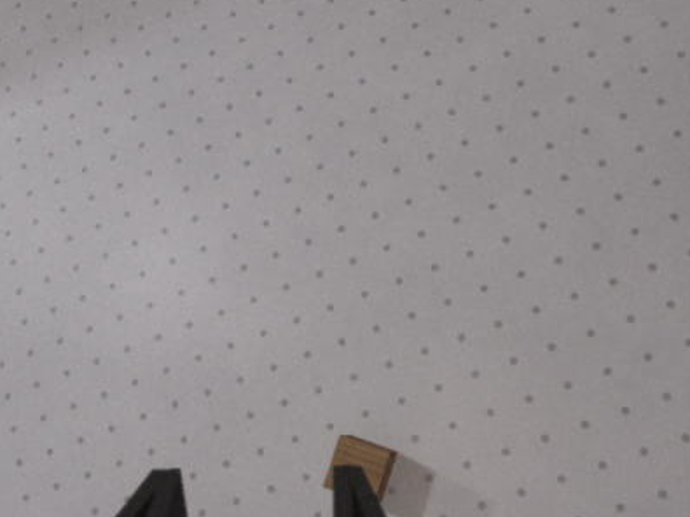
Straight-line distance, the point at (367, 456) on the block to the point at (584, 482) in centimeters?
I'd say 9 cm.
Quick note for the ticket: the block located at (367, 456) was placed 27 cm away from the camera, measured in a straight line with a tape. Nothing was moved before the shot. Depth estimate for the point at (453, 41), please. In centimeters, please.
The depth is 33 cm.
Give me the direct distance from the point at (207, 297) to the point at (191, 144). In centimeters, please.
8 cm
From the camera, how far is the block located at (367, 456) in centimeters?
It's 27 cm away.
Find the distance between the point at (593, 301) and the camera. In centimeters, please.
The camera is 29 cm from the point at (593, 301).
